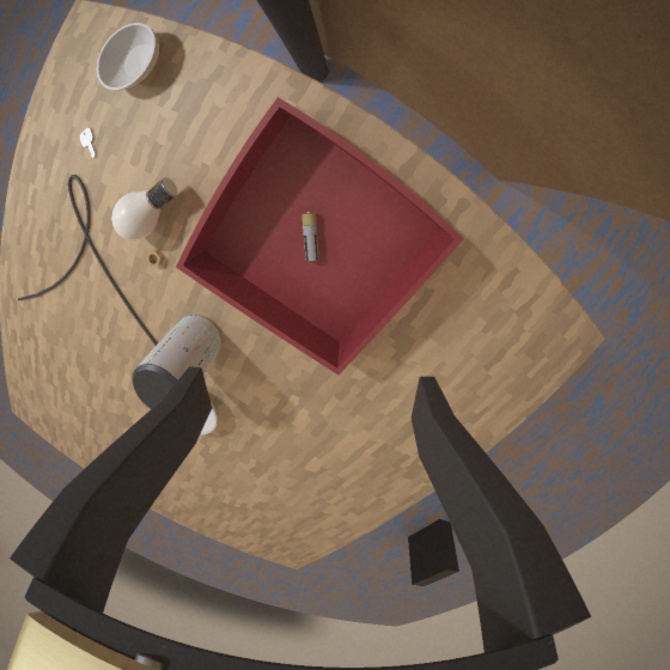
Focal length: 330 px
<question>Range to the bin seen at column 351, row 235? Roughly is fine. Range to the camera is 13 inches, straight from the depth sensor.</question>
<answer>From what you told me, 13 inches.</answer>
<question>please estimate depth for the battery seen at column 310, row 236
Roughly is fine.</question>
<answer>Depth: 13 inches.</answer>
